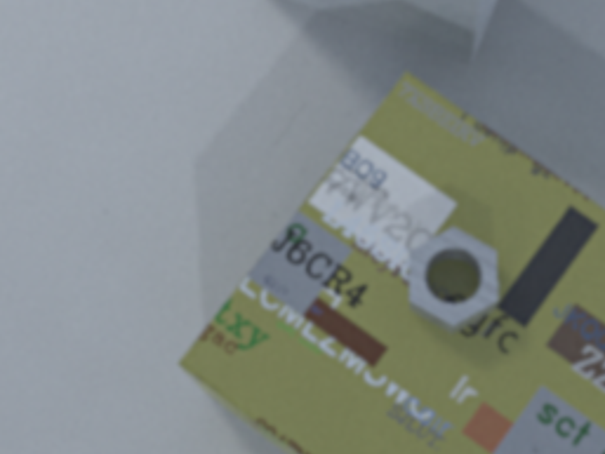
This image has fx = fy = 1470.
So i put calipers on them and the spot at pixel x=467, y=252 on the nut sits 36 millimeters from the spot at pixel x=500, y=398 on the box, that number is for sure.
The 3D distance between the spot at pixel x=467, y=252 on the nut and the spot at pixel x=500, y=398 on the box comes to 36 millimeters.
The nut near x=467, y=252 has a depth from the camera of 349 millimeters.
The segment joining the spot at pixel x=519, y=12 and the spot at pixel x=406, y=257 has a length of 109 millimeters.
